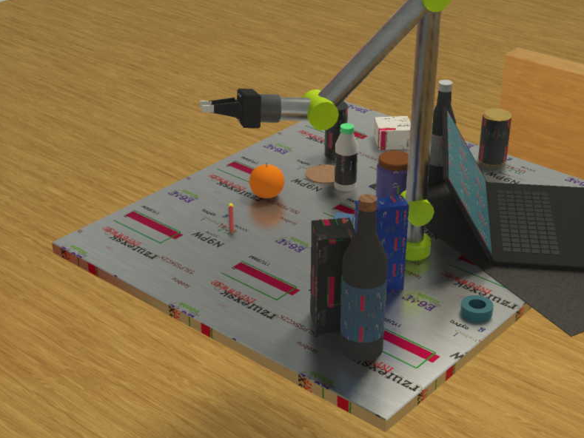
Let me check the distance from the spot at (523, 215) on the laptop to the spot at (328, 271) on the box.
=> 0.6 meters
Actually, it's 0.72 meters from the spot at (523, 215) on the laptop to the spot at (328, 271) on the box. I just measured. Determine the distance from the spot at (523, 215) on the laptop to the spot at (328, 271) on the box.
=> 0.72 meters
